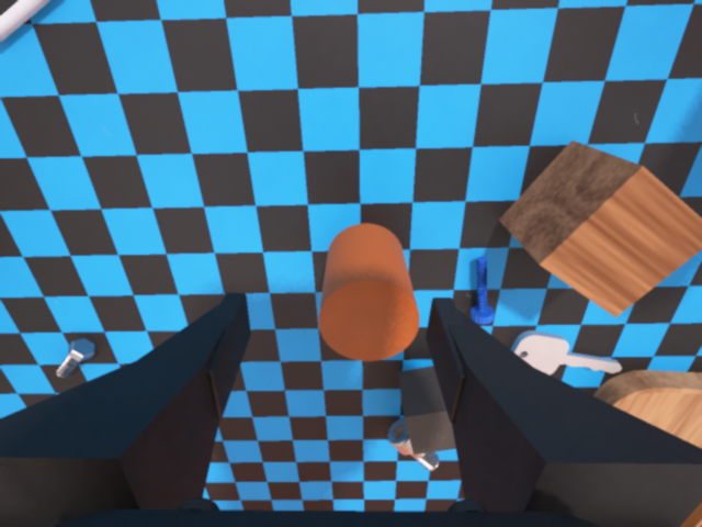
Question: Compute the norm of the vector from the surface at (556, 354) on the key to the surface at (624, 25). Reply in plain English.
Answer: Measured point to point, the surface at (556, 354) on the key and the surface at (624, 25) are 131 millimetres apart.

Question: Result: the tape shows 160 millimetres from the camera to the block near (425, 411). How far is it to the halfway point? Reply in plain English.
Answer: It works out to 80 millimetres.

